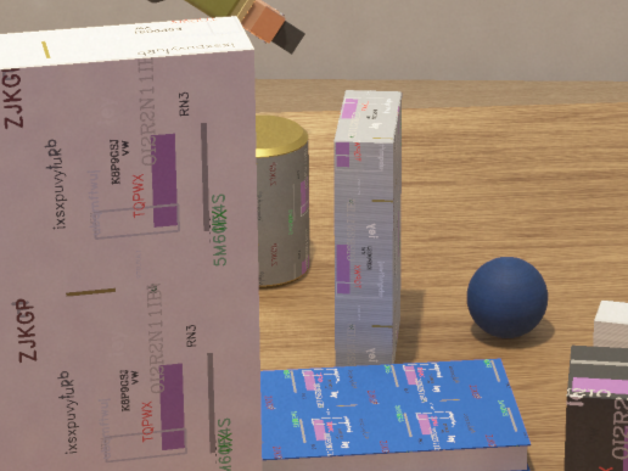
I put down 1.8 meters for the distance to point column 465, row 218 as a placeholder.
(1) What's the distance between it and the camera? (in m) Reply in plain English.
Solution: It's about 1.94 meters away.
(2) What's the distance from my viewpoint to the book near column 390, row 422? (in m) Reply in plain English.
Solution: That's 1.61 meters.
